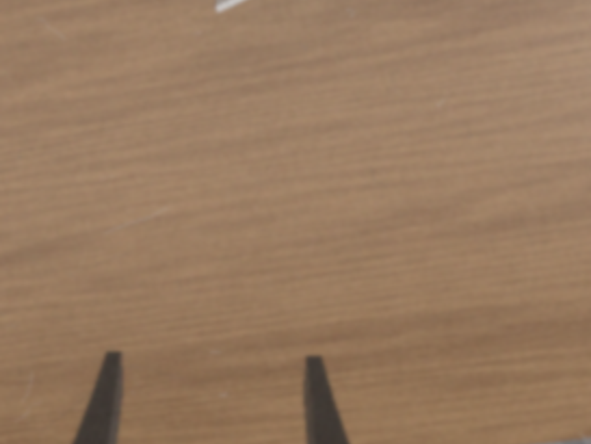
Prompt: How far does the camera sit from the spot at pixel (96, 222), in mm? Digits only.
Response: 294

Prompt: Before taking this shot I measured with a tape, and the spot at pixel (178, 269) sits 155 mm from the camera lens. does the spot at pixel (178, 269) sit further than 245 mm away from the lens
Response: Nope

